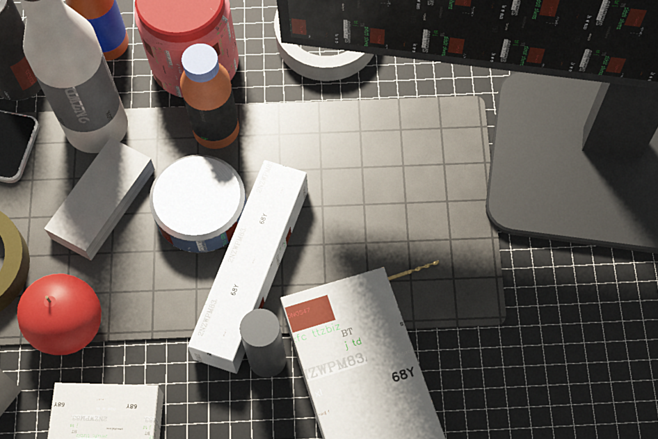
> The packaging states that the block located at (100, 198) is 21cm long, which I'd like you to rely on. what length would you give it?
21cm
